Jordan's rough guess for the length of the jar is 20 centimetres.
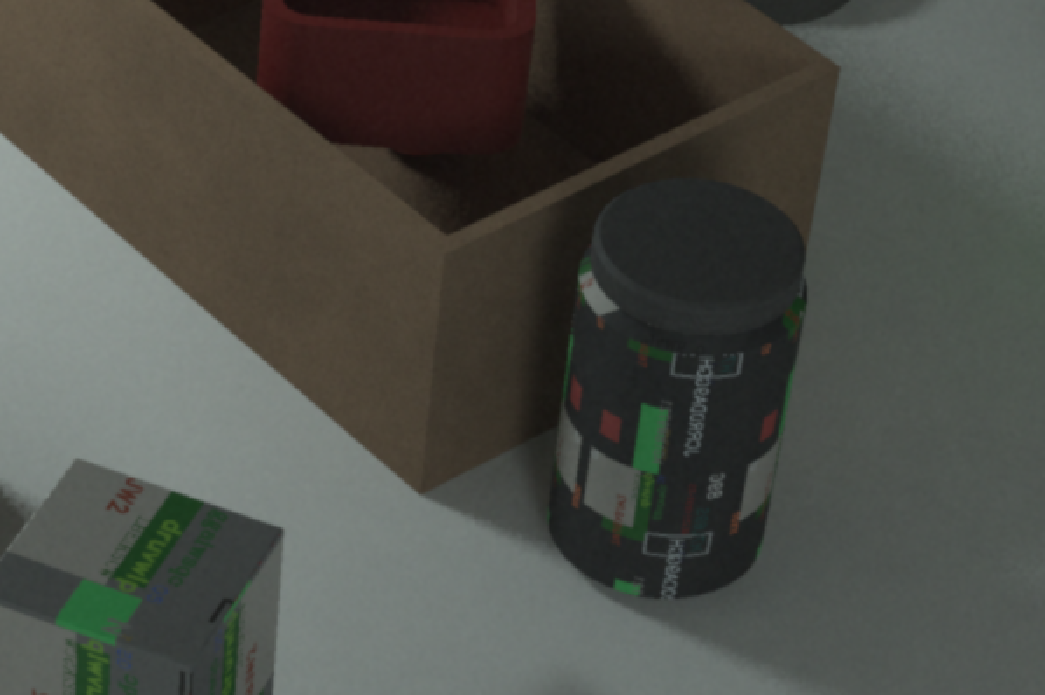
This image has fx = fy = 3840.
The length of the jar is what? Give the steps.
Distance from the camera ~ 141.0 cm
Edges: (648, 596), (708, 181)
Span in pixels = sqrt((708 - 648)**2 + (596 - 181)**2) = 419 px
Physical span = distance from the camera * span in pixels / focal length = 141.0 * 419 / 3840 = 15.4 cm
